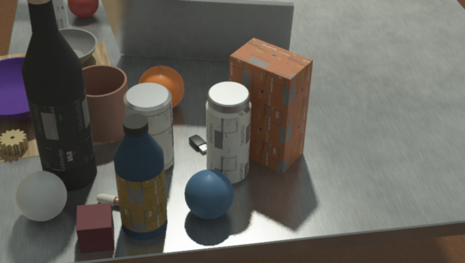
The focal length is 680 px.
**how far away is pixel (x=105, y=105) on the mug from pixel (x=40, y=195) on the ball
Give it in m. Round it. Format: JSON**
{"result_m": 0.19}

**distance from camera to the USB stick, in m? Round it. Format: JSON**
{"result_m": 1.04}

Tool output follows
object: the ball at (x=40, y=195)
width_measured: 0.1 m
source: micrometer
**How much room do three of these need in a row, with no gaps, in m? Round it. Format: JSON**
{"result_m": 0.3}

